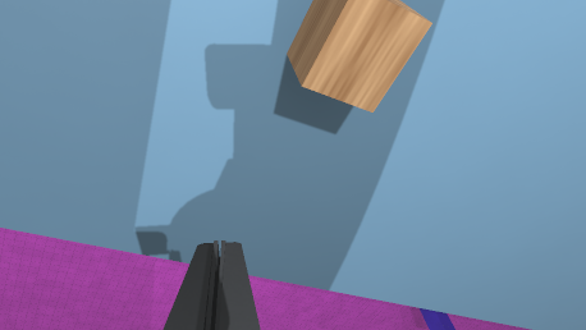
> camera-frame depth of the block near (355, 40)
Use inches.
6.8 in
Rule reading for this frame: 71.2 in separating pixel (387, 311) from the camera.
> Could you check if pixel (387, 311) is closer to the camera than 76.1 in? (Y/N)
Y
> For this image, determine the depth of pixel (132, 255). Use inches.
51.3 in
